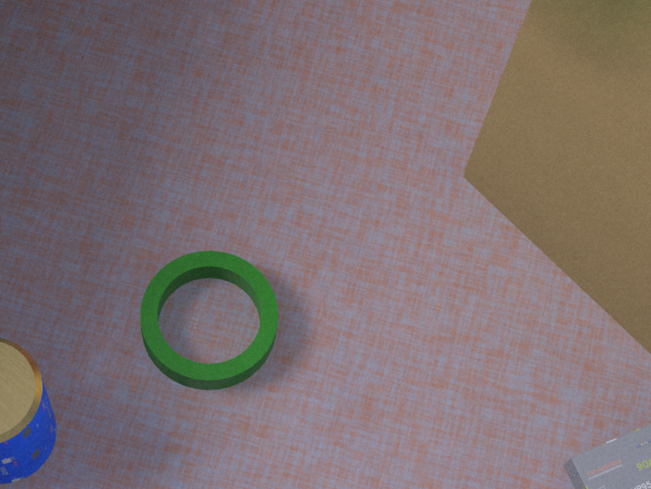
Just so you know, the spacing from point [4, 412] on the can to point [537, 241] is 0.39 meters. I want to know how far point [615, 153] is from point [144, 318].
About 0.32 meters
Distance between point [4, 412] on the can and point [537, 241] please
0.39 meters
